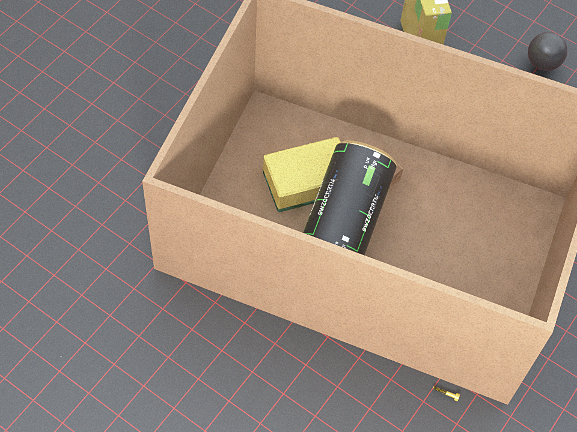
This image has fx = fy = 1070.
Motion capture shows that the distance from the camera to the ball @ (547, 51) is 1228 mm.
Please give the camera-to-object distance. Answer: 1228 mm
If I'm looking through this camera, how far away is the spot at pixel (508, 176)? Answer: 1179 mm
